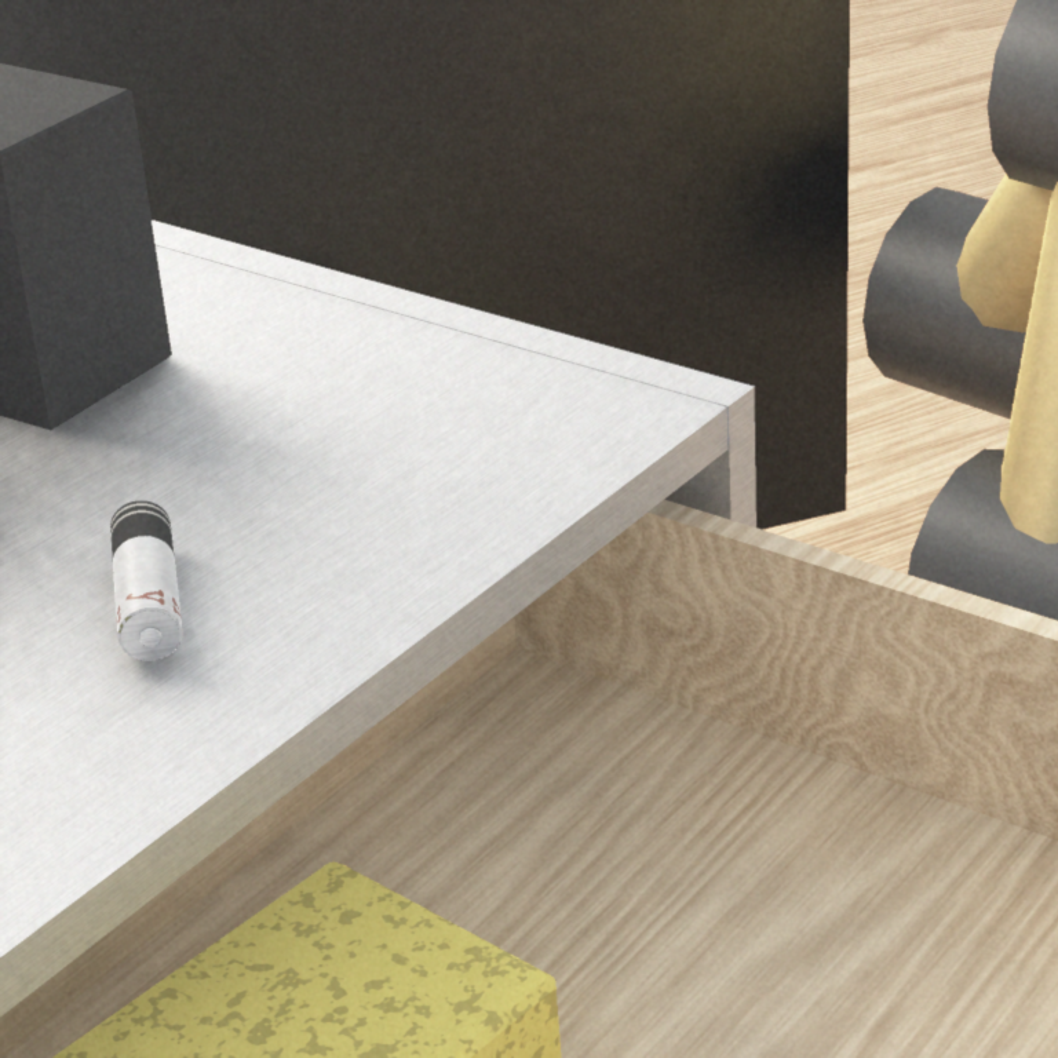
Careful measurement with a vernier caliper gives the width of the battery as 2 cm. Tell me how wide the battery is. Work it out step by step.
Real size ~ 2.0 cm, as given
Answer: 2.0 cm
